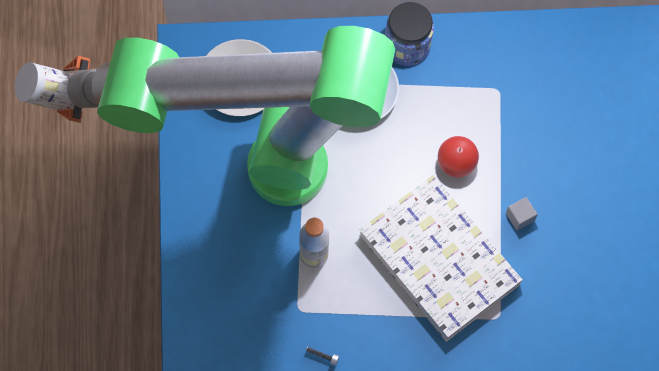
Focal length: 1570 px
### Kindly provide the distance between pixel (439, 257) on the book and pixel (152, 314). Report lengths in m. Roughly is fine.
Looks like 1 metre.

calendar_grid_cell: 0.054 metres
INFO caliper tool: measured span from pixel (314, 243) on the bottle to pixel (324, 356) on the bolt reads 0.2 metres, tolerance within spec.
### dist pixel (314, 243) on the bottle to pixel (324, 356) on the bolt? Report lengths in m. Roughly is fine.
It comes to 0.2 metres.

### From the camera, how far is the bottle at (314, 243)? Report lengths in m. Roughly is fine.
It's 2.6 metres away.

